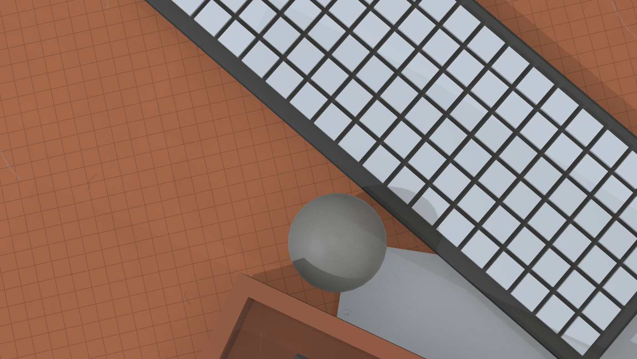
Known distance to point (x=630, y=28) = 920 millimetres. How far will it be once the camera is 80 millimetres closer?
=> Going by the figure you gave, it's 840 millimetres.
